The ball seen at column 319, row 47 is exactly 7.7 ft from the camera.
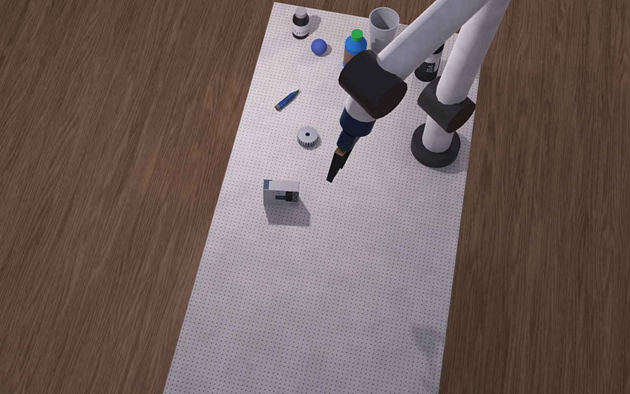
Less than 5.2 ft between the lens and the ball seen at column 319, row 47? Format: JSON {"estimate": false}
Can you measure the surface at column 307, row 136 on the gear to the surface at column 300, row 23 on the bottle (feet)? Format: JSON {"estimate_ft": 1}
